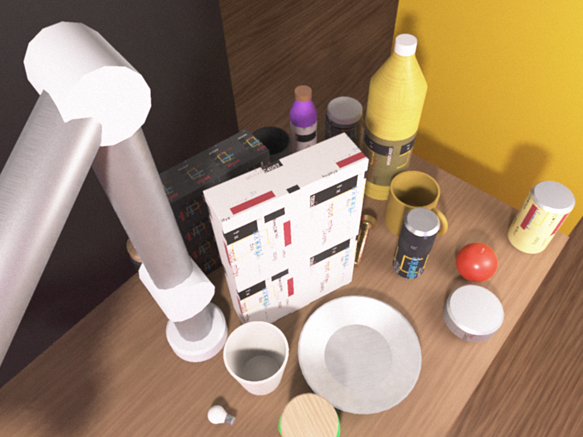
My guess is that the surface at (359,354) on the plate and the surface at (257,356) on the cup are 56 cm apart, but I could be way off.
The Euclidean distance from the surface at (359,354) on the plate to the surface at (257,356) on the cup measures 15.5 cm.
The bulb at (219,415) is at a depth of 68.5 cm.
